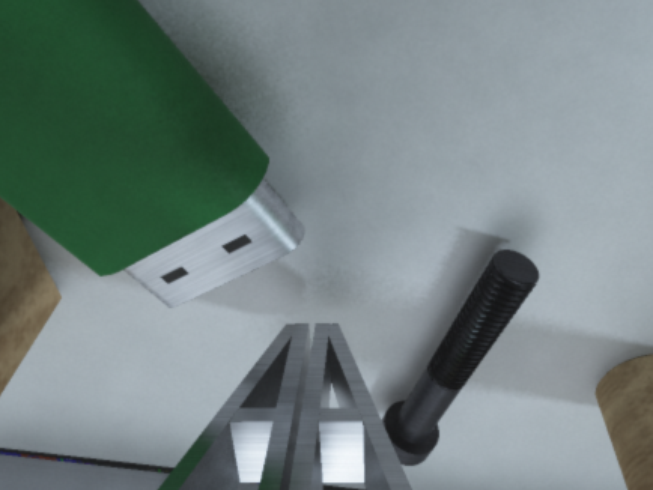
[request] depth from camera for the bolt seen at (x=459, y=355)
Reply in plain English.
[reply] 0.093 m from the camera.
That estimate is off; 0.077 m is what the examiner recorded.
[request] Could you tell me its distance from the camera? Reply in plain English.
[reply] It's 0.077 m, as stated.
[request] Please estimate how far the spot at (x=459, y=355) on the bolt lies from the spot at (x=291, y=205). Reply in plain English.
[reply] Straight line: 0.032 m.
